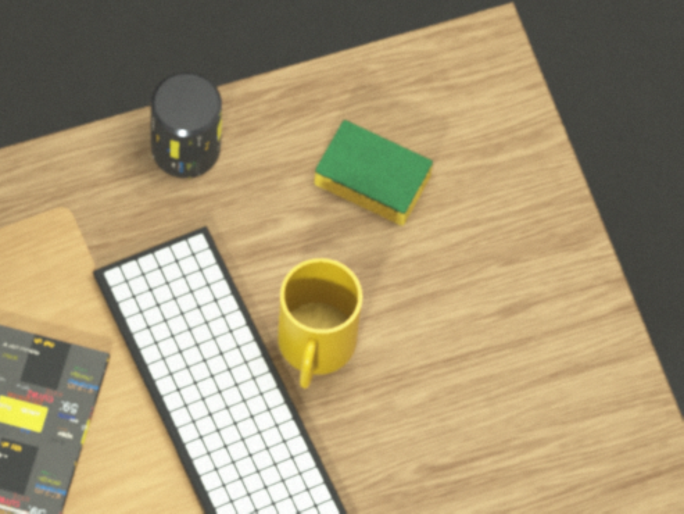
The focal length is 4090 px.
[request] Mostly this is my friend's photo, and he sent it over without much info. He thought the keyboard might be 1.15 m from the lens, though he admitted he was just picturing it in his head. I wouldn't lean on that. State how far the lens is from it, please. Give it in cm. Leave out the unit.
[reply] 420
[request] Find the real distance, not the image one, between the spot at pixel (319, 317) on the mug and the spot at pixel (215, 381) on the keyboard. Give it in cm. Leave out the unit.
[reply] 13
